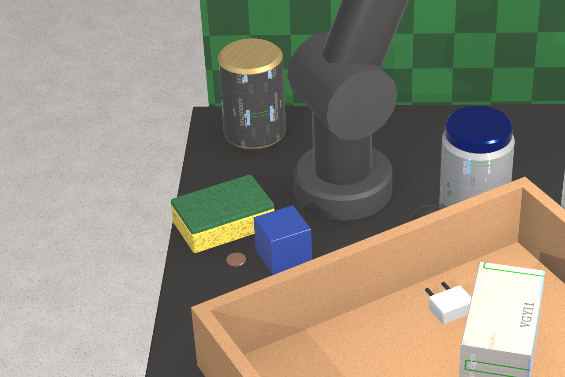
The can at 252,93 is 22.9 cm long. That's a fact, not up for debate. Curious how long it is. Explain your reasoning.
True size ≈ 22.9 cm (your figure)
So the length is 22.9 cm.
